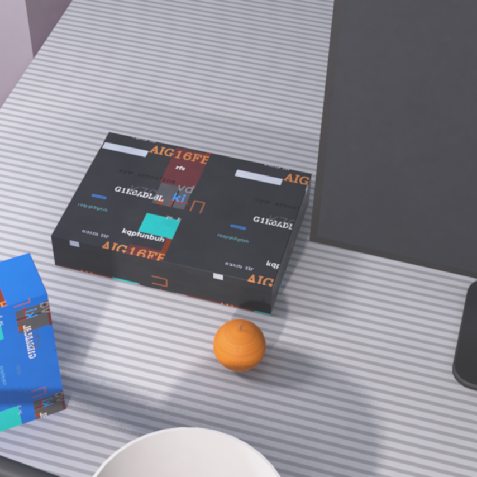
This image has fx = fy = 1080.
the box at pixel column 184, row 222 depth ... 4 feet
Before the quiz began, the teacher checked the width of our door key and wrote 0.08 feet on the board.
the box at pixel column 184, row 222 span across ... 1 foot
